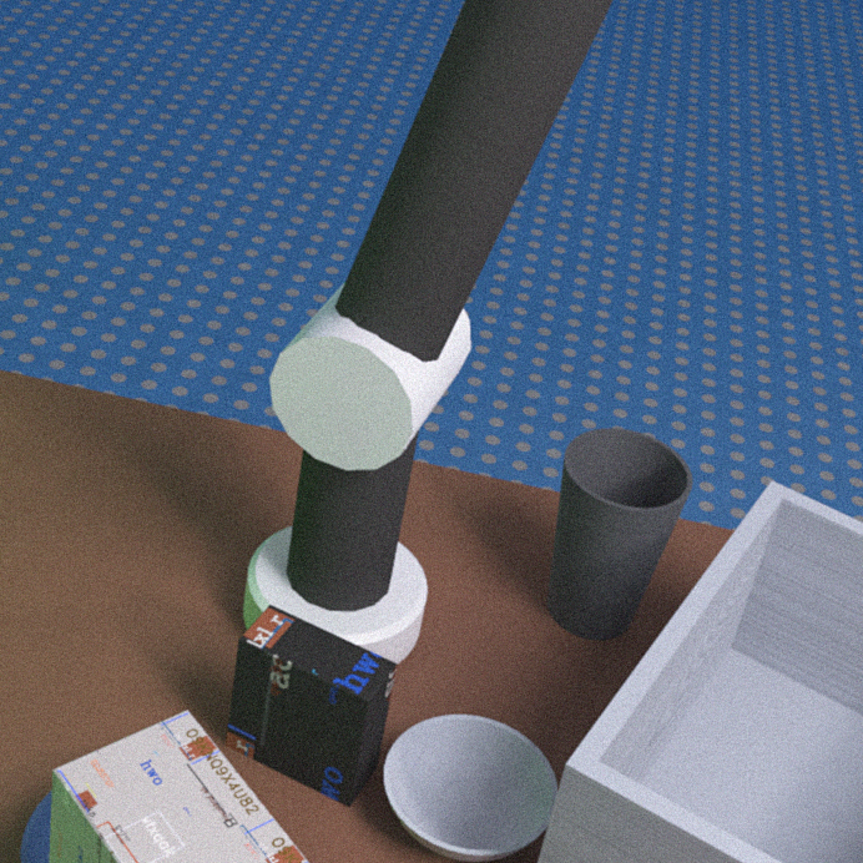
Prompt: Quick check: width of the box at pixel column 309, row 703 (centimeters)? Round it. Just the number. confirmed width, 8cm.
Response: 8

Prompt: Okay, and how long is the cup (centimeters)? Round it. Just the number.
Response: 12

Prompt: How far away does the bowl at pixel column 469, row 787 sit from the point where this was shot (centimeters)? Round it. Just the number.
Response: 81

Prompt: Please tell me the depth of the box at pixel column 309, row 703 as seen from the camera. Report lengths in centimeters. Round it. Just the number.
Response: 77

